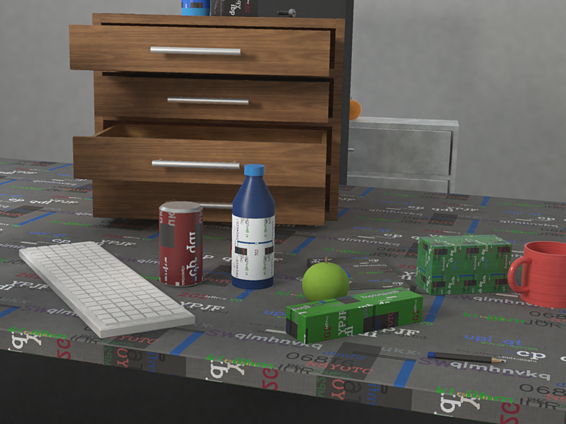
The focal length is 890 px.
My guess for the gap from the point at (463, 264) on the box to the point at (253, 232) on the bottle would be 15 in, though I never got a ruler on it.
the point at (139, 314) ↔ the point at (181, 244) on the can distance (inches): 7.1
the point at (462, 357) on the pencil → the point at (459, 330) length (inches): 4.6
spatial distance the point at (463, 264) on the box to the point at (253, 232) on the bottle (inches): 12.6
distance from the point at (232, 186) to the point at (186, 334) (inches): 22.6
